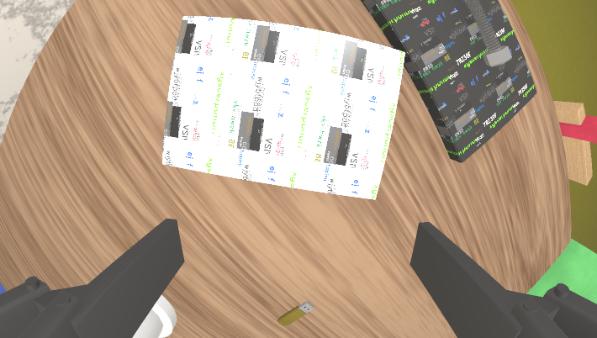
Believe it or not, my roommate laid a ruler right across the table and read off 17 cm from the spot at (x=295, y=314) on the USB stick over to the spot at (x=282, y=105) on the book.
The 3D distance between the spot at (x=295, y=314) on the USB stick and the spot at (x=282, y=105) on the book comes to 17 cm.
